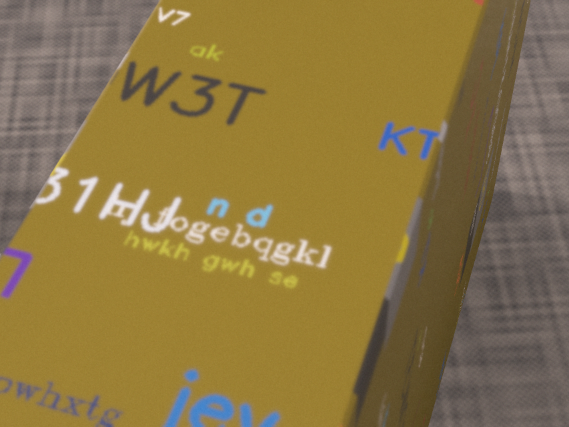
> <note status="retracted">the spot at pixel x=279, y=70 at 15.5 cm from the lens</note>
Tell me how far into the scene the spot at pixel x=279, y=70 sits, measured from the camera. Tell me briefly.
Roughly 20.5 cm from the viewpoint.
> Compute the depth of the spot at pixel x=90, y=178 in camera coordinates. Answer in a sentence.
The spot at pixel x=90, y=178 sits about 18.8 cm away.
